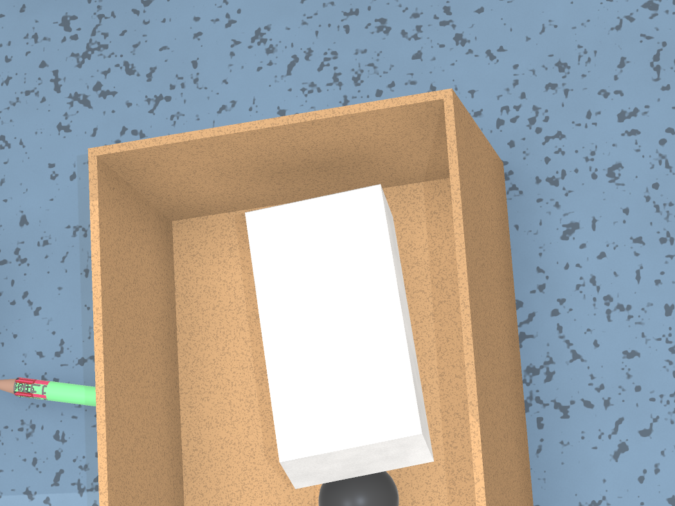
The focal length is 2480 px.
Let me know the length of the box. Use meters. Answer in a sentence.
Along its longest axis, the box measures 0.15 m.
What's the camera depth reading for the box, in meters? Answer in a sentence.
The z-distance from the camera to the box is 1.29 m.
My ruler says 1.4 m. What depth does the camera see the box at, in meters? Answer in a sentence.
The distance from the camera to the box is 1.4 m.
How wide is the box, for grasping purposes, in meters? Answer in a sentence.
Edge to edge, the box spans 0.08 m.
